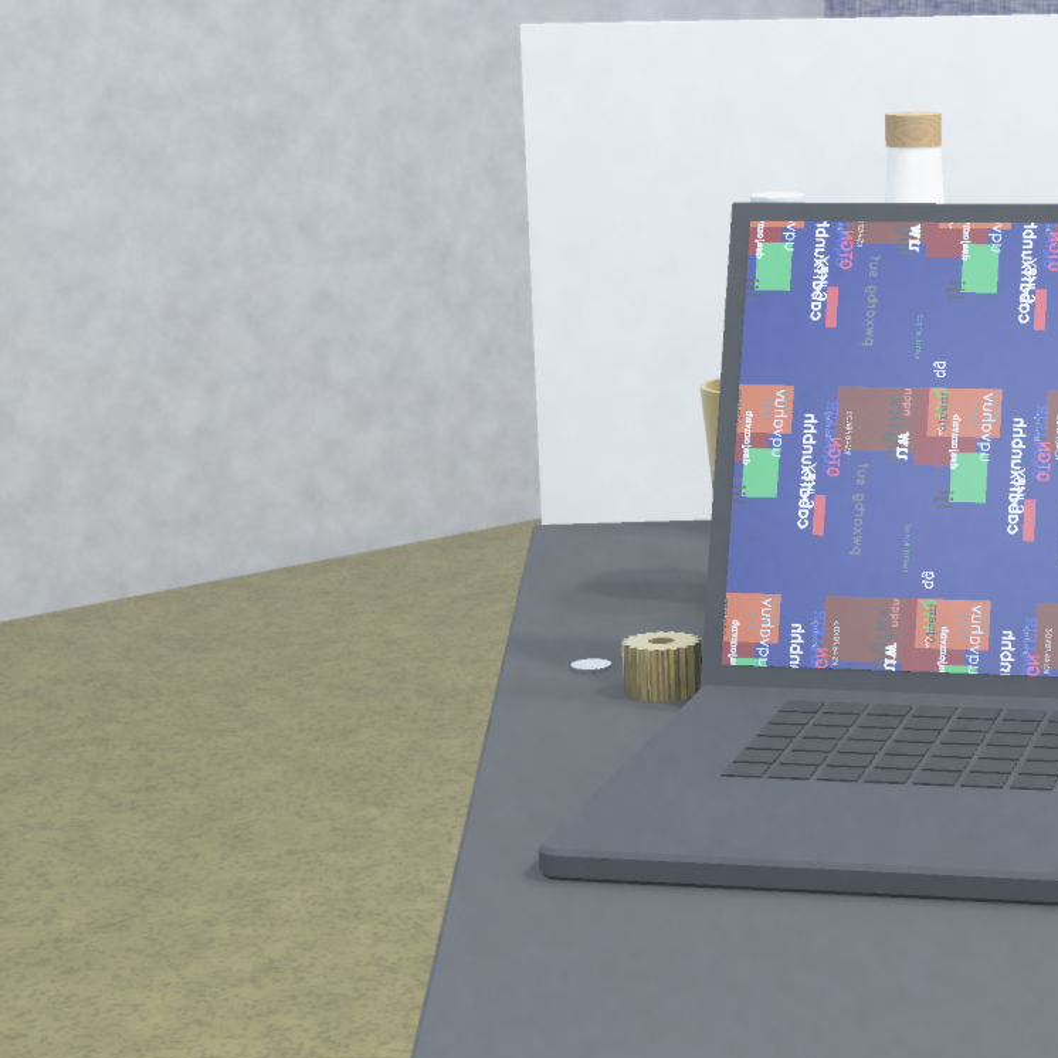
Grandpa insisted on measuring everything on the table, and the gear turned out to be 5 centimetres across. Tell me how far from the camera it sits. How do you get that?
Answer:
Real size ≈ 5.0 cm (as stated)
Edges: (623, 666), (701, 666)
Apparent size = 701 − 623 = 78 px
Focal length ≈ 3030 px
Depth = focal length × real size ÷ apparent size = 3030 × 5.0 ÷ 78 = 194.2 cm
